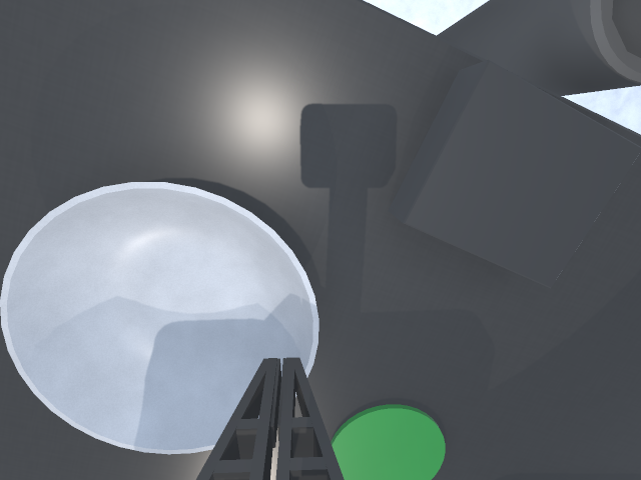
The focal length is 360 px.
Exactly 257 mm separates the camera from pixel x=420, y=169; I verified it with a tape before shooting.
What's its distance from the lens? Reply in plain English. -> According to the information above, 257 mm.
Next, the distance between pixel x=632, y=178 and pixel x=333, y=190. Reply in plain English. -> It comes to 250 mm.
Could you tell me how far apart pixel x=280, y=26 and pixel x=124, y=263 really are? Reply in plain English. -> It comes to 209 mm.
